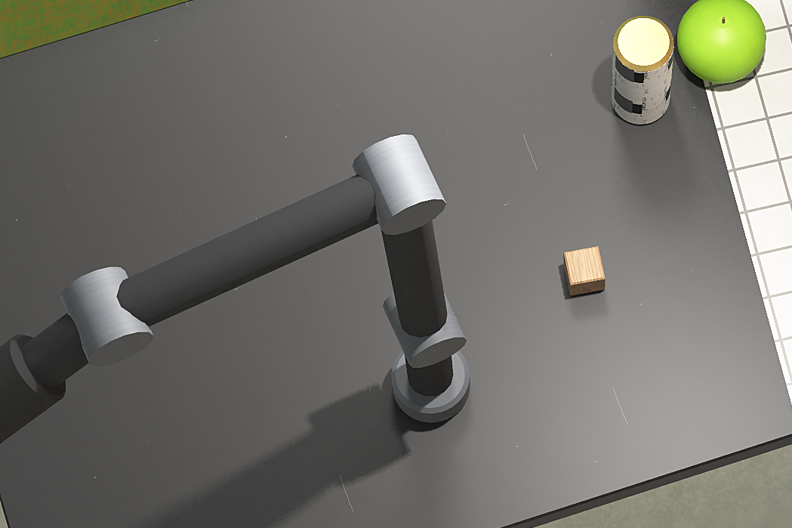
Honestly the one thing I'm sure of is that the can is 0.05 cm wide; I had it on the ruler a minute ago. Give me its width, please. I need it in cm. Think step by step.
0.05 cm can't be right, so I'll go by the picture.
Depth ≈ 318.7 cm
Opposite edges: (612, 69), (671, 71)
Apparent size = √((671 − 612)² + (71 − 69)²) = 59 px
Focal length ≈ 3620 px
Actual size = depth × apparent size ÷ focal length = 318.7 × 59 ÷ 3620 = 5.2 cm
